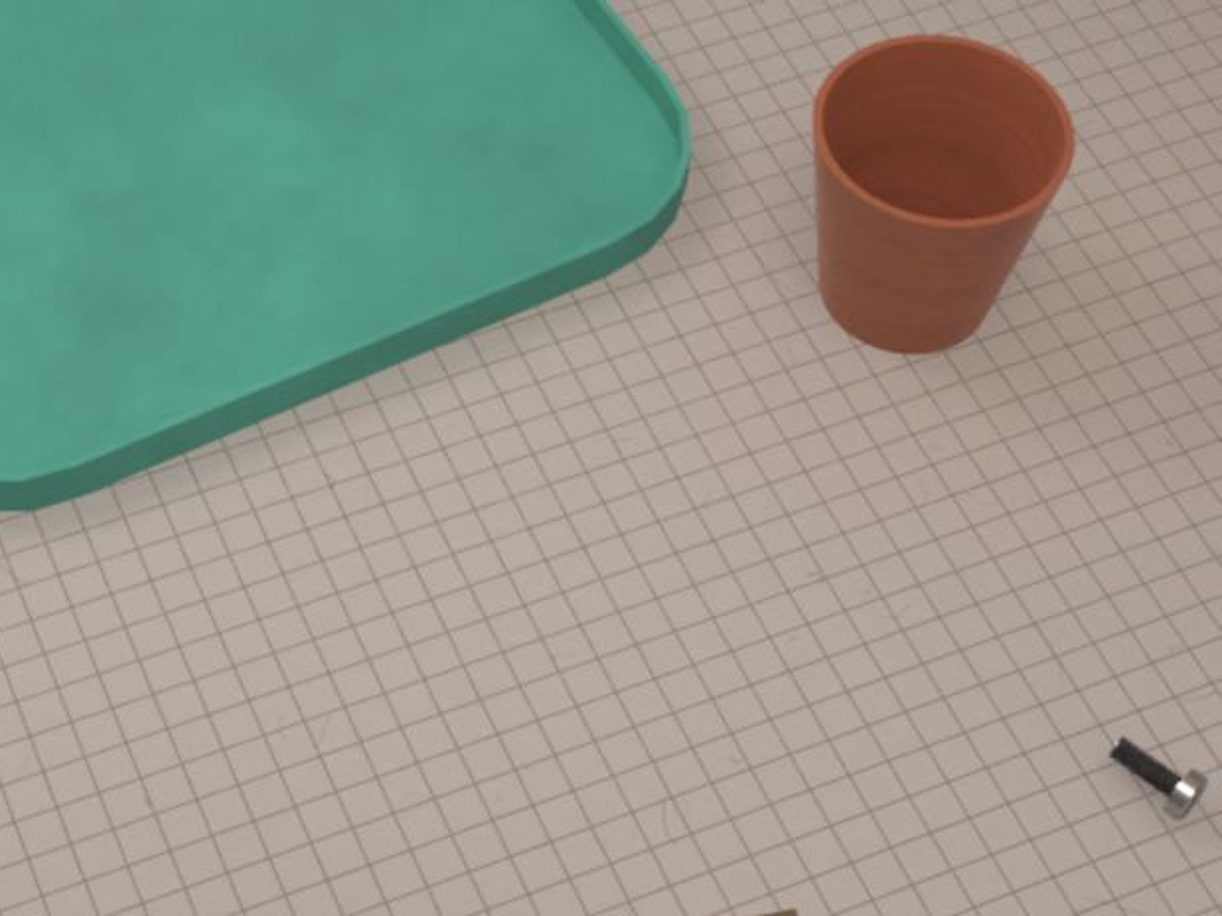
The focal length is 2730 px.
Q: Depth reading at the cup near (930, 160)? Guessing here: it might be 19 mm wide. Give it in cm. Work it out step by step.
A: Physical size ≈ 7.6 cm
Edge pixels: (811, 126), (1024, 248)
Size in pixels = √((1024 - 811)² + (248 - 126)²) = 245 px
Depth = focal length × physical size / size in pixels = 2730 × 7.6 / 245 = 84.7 cm
